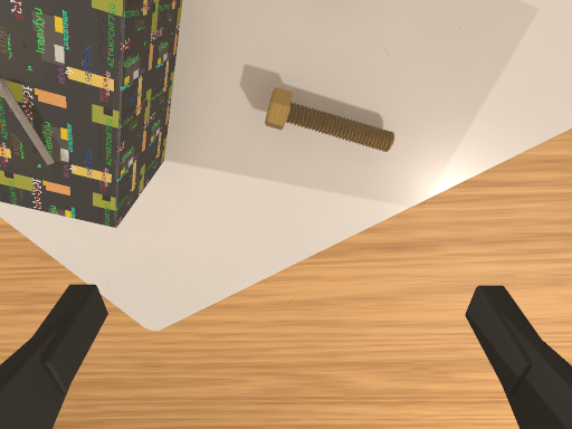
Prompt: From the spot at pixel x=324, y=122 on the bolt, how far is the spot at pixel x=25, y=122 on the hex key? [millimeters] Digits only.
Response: 177

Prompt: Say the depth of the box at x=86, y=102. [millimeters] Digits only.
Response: 169

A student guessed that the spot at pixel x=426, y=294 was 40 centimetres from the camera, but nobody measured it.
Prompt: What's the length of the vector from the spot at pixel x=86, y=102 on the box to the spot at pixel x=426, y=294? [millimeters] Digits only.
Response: 347

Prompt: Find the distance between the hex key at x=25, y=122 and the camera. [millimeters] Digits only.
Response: 171

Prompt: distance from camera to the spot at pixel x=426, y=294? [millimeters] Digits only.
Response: 374

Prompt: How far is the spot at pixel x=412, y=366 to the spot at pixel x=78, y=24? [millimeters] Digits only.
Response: 470

